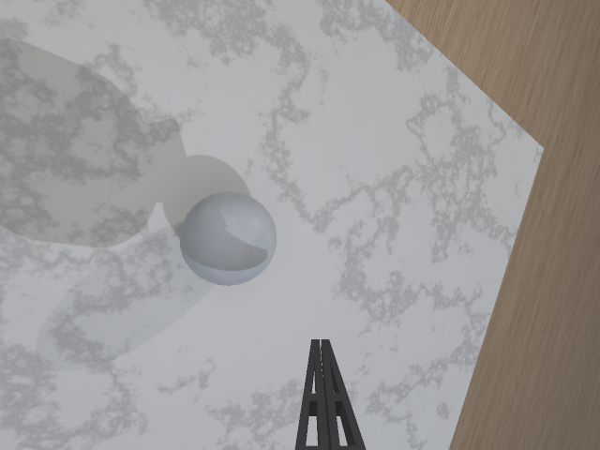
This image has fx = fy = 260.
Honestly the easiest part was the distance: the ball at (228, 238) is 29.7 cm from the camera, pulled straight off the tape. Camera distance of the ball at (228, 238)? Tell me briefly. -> Depth: 29.7 cm.
